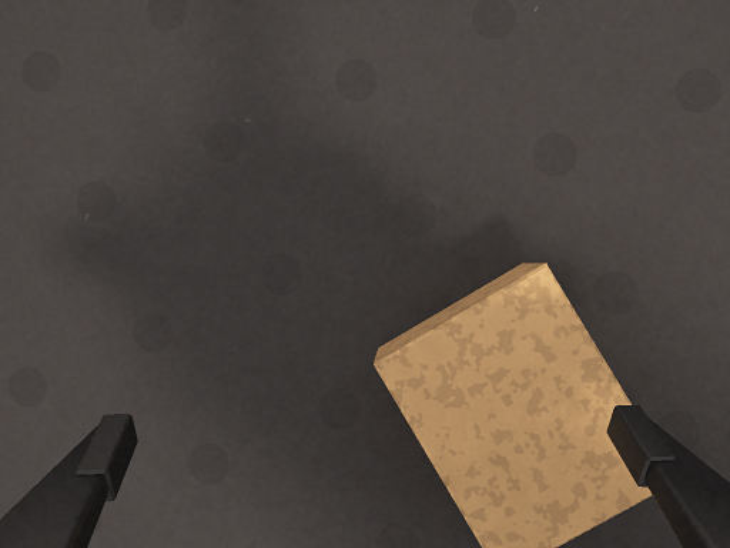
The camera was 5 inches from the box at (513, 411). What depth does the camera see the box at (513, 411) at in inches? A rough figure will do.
5 inches

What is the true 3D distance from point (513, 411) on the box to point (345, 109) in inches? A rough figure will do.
4 inches

